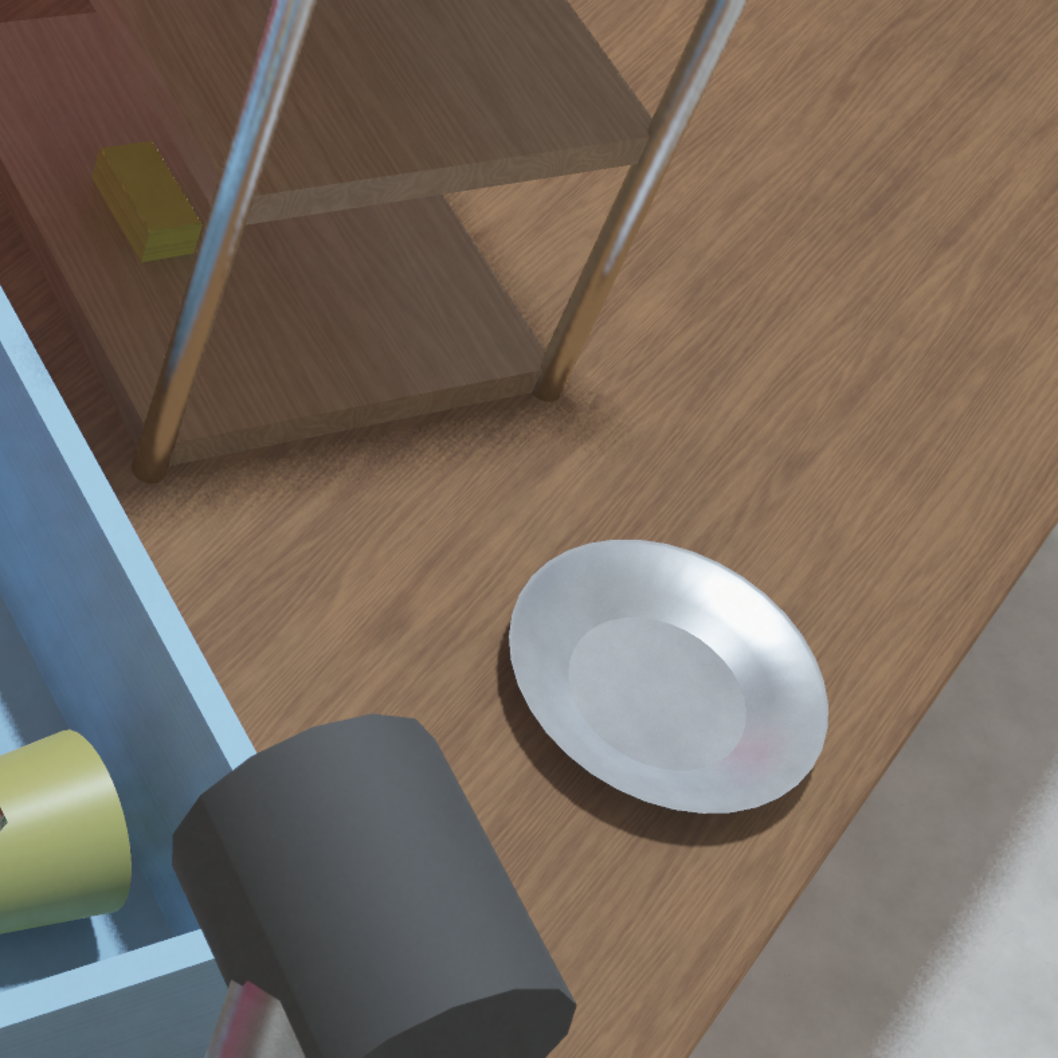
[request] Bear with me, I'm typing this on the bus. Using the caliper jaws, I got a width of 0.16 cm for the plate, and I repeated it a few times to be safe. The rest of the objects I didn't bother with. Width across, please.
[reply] I think there's been a mix-up: it looks like 0.16 meters, not 0.16 cm.
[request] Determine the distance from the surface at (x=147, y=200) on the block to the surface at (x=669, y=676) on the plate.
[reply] 0.35 meters
